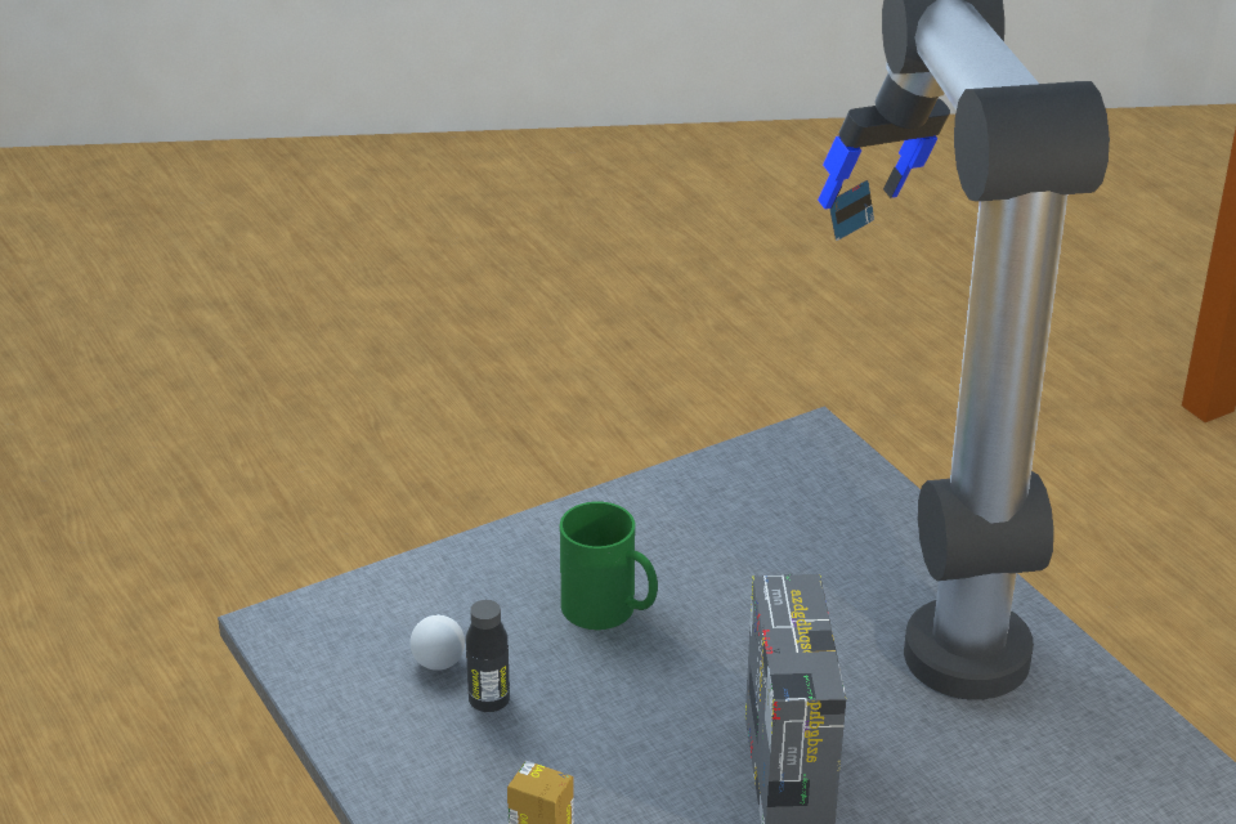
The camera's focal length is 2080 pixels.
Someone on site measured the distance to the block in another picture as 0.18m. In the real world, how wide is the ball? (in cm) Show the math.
Distance from the camera ≈ 213.7 cm
Edges: (411, 643), (464, 643)
Span in the image = 464 − 411 = 53 px
Real span = distance from the camera × span in the image ÷ focal length = 213.7 × 53 ÷ 2080 = 5.4 cm
